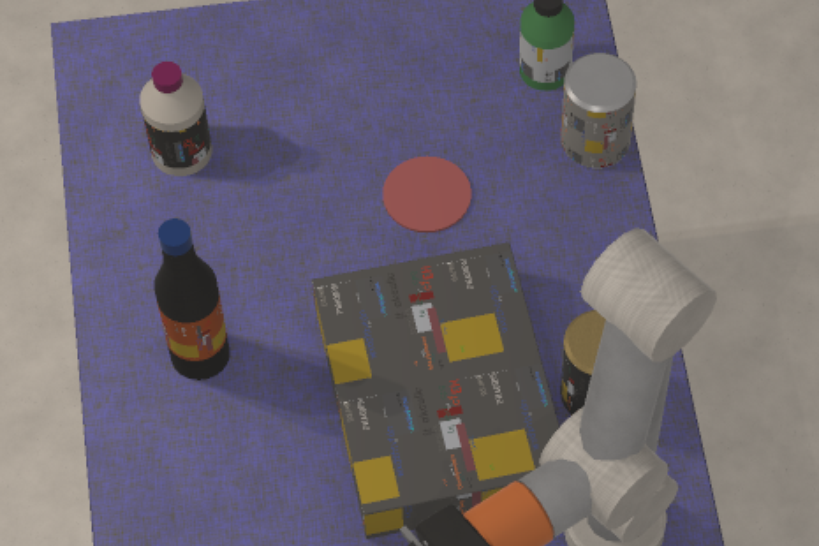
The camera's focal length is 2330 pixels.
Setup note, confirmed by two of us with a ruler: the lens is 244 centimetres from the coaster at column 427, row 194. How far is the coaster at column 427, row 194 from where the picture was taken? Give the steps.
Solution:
Depth ≈ 244.0 cm (as stated)
No estimate is needed, so the answer is 244.0 cm.
